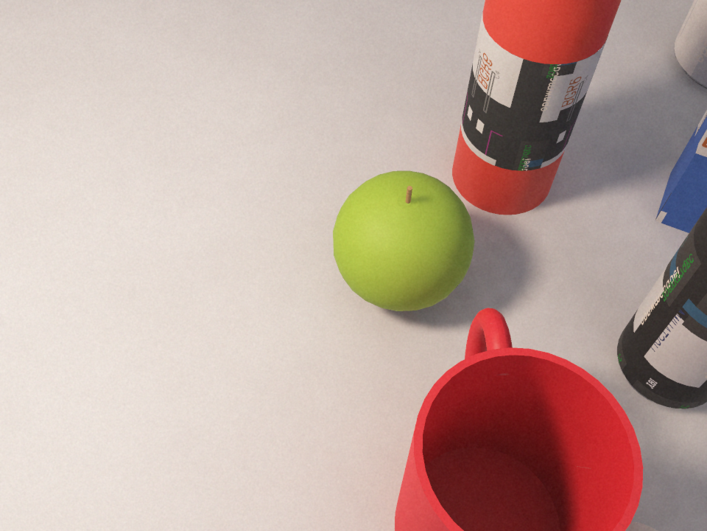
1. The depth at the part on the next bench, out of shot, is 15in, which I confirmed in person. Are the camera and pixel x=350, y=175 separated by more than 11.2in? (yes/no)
yes
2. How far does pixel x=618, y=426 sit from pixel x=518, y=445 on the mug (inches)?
3.3in
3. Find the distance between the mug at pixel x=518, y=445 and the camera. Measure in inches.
13.6in
